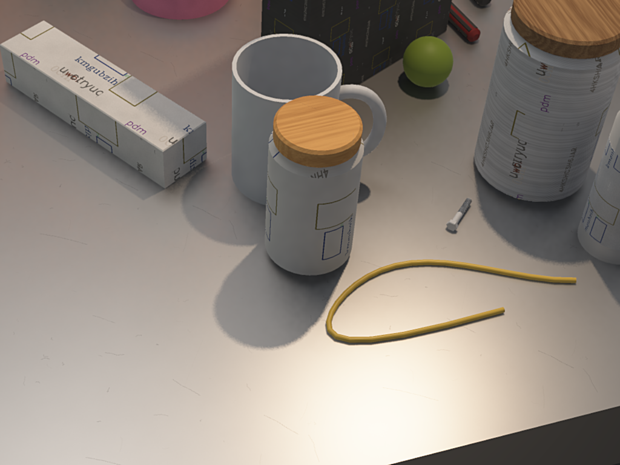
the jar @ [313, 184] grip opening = 2.5 inches
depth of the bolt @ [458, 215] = 32.6 inches
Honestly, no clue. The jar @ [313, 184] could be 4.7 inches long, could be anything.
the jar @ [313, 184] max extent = 5.1 inches
